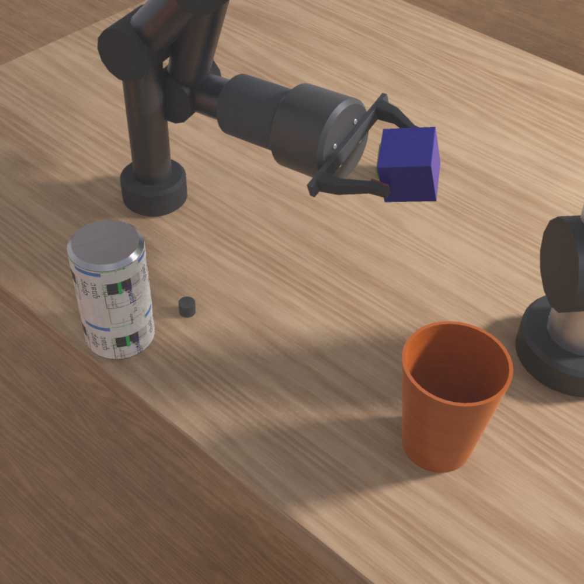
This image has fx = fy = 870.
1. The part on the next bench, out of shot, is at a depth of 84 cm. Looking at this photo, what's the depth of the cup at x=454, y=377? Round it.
74 cm
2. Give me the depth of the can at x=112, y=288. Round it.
74 cm
